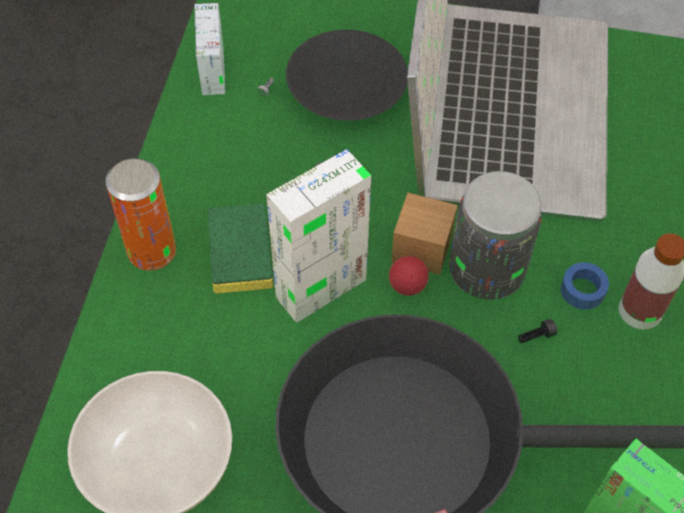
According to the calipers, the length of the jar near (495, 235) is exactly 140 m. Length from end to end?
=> 140 m can't be right. It looks like about 140 mm.
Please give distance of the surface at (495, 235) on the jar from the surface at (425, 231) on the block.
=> 103 mm.
